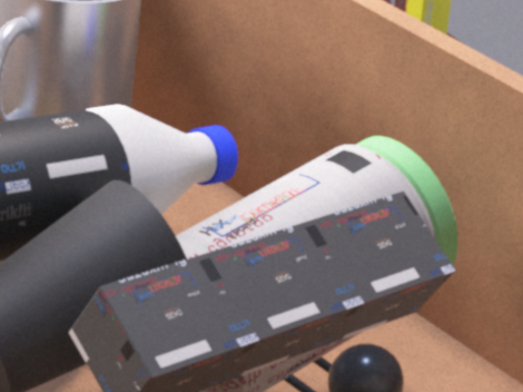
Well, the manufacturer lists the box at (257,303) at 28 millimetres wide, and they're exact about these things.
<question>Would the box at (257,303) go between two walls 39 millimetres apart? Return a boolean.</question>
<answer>true</answer>
